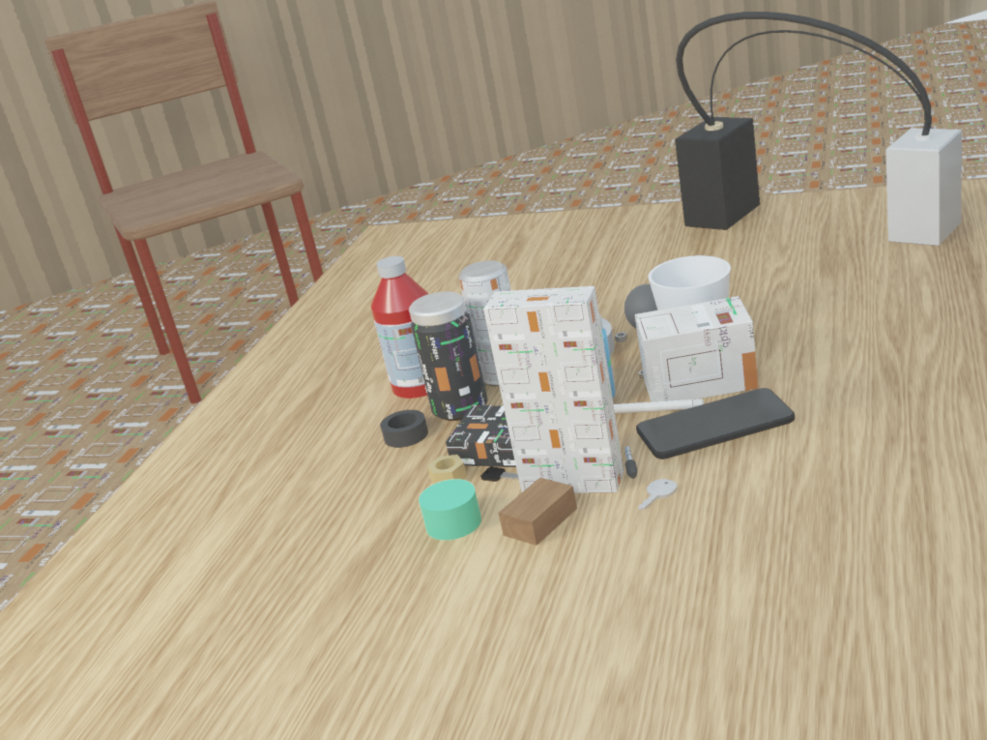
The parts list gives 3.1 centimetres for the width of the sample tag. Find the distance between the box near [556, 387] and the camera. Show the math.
Physical span ≈ 9.9 cm
Edge pixels: (502, 400), (609, 383)
Span in pixels = √((609 − 502)² + (400 − 383)²) = 108 px
Focal length ≈ 1190 px
Distance = focal length × physical span / span in pixels = 1190 × 9.9 / 108 = 109.1 cm
